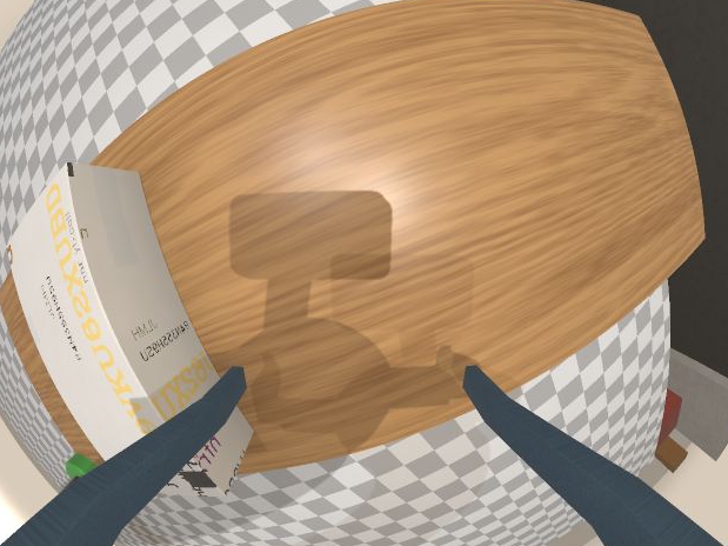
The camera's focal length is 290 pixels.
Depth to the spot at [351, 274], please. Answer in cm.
~11.9 centimeters
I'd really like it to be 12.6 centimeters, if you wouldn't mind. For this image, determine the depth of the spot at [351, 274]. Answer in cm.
~11.9 centimeters
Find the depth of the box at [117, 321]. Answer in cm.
~7.3 centimeters
